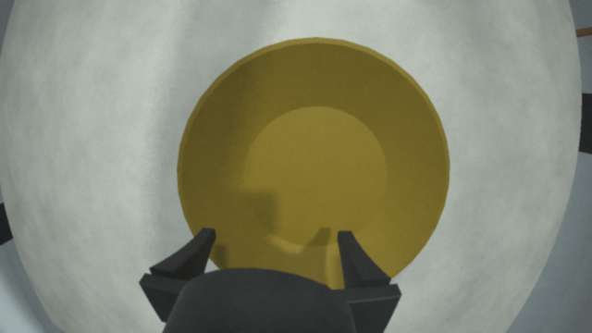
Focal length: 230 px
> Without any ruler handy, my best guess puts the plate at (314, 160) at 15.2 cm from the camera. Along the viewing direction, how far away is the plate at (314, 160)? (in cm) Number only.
13
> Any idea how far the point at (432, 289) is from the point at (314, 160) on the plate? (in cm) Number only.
15.2
